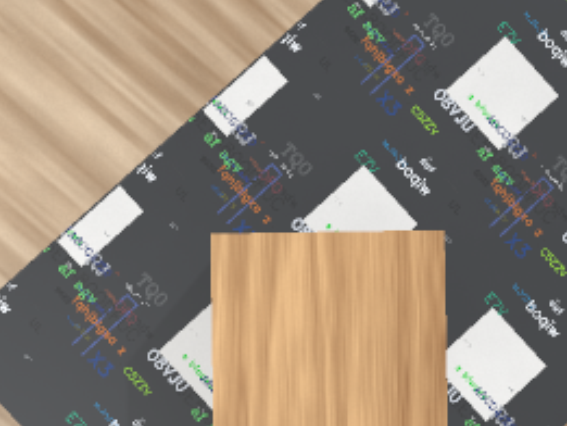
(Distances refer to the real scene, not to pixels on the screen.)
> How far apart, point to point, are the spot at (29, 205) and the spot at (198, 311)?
6.4cm
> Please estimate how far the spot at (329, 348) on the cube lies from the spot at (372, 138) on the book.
8cm
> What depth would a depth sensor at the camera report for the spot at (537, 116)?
31.6cm
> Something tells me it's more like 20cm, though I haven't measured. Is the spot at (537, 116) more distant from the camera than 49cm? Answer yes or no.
no
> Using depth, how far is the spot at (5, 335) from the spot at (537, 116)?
16.8cm
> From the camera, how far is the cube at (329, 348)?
26.2cm
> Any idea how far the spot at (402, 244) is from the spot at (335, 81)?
7.6cm
